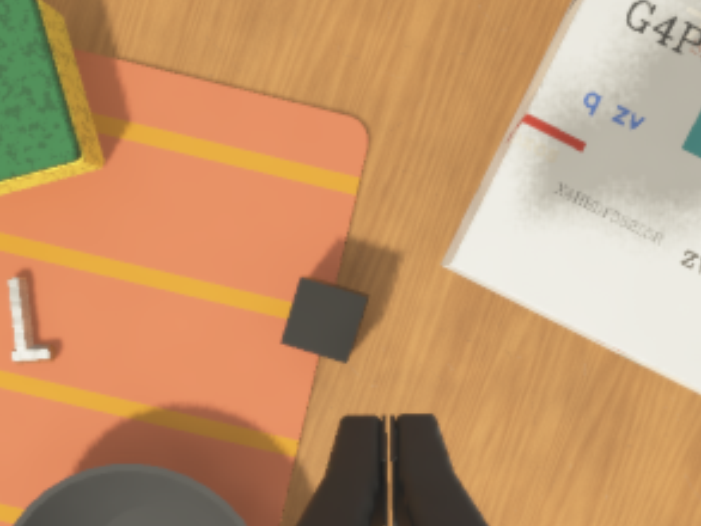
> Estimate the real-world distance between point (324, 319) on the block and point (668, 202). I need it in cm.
Taking depth into account, point (324, 319) on the block and point (668, 202) are 13.5 centimeters apart.
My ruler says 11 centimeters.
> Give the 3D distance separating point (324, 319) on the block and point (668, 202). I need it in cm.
Straight-line distance, point (324, 319) on the block to point (668, 202): 11 centimeters.
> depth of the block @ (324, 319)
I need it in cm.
In camera coordinates, the block @ (324, 319) has a depth of 24.2 centimeters.
